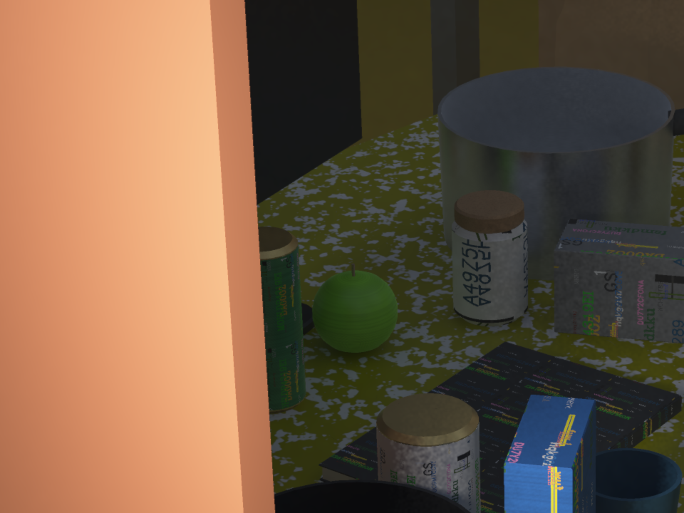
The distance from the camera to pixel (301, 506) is 154 centimeters.
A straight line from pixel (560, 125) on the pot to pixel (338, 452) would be 53 centimeters long.
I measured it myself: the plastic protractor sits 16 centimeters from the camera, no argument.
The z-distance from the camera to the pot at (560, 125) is 217 centimeters.
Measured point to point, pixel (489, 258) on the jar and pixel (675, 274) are 15 centimeters apart.
